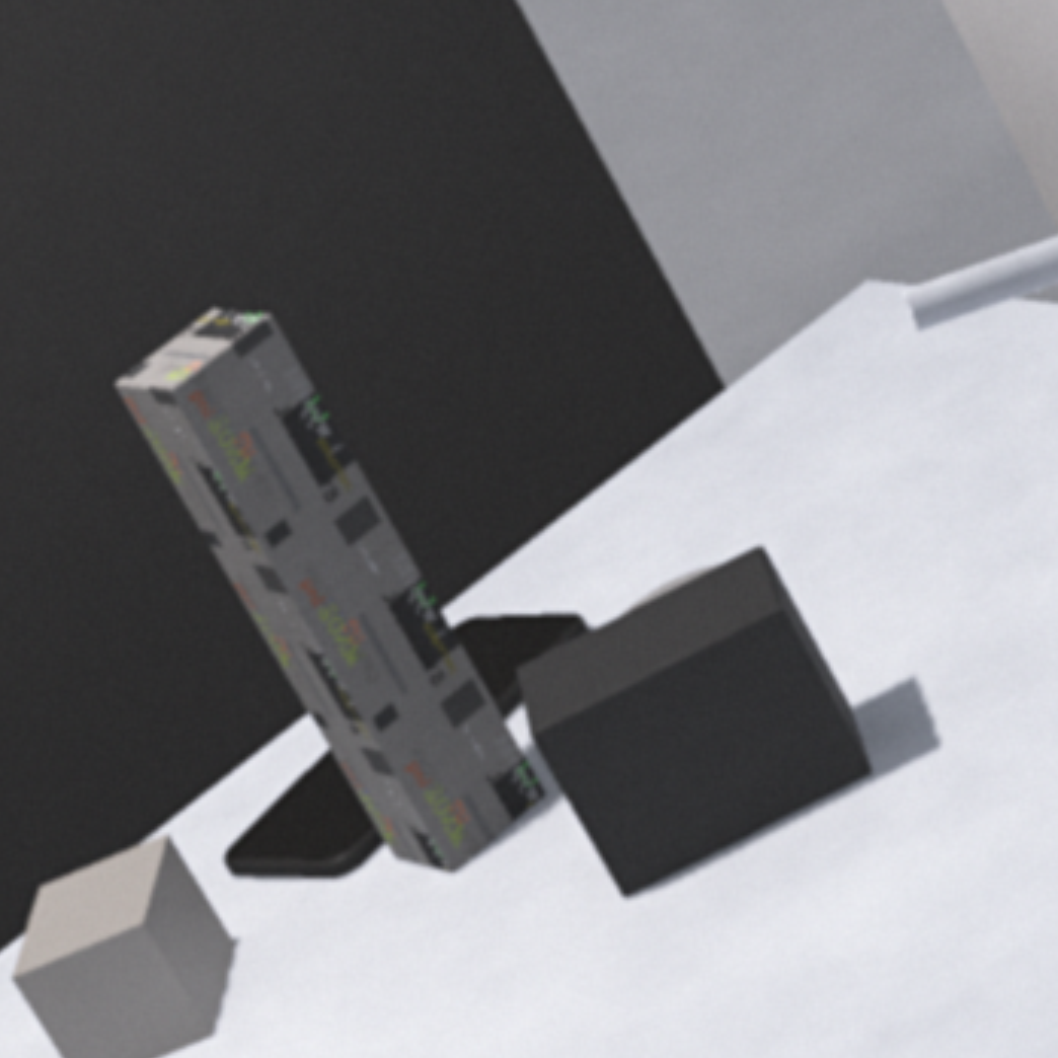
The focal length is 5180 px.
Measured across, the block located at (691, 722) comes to 0.1 metres.
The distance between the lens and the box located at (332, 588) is 1.8 metres.
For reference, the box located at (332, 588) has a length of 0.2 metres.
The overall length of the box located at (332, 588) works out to 0.2 metres.
